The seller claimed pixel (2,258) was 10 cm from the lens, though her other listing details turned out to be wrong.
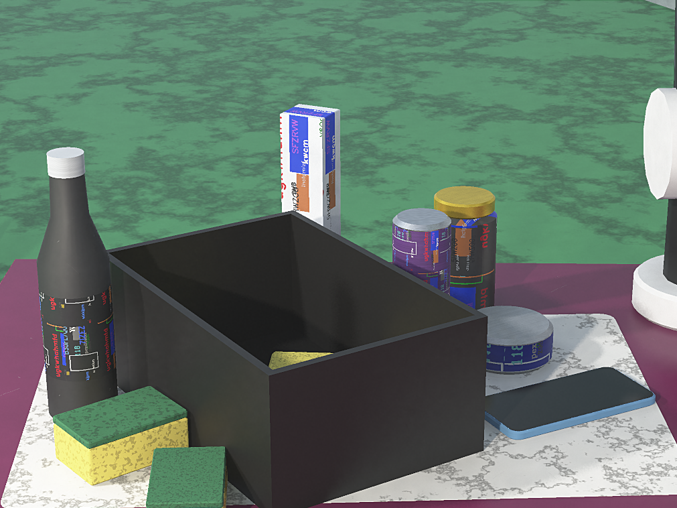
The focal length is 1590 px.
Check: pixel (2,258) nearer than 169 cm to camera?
no
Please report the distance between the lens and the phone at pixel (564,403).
137 cm
